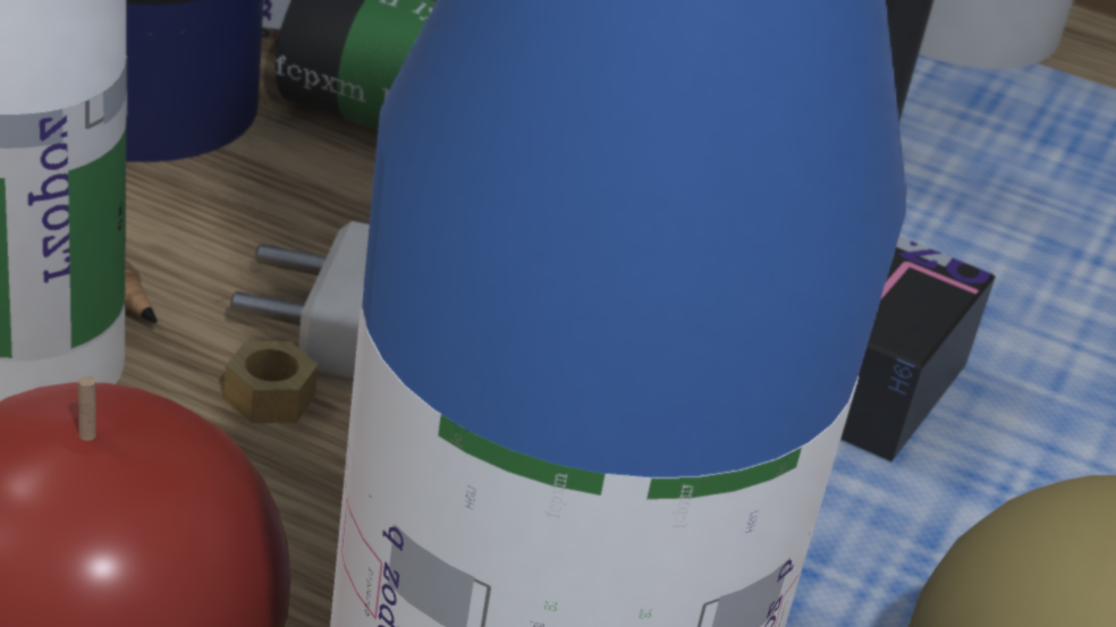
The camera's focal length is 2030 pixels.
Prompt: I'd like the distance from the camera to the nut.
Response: 400 mm

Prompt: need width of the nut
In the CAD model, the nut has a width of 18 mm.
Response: 18 mm

